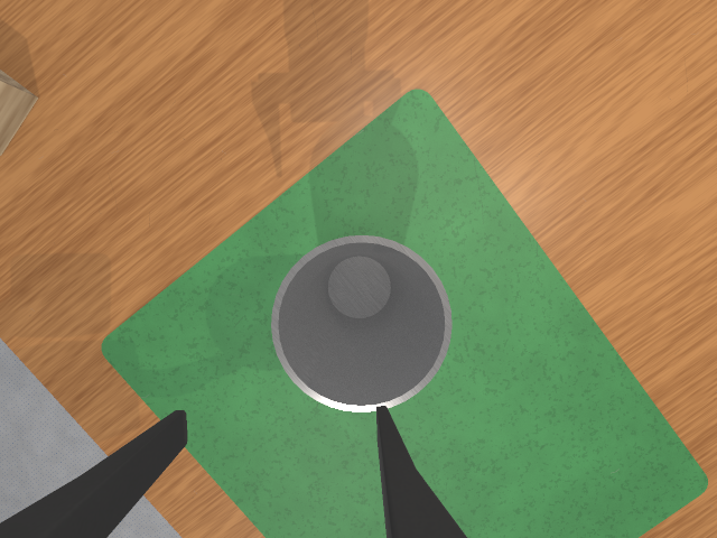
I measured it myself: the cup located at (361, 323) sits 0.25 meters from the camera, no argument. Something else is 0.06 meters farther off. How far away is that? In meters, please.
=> 0.31 meters
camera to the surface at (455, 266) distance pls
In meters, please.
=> around 0.26 meters
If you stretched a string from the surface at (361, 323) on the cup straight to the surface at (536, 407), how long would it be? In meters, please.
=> around 0.17 meters
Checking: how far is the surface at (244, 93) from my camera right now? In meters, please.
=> around 0.25 meters
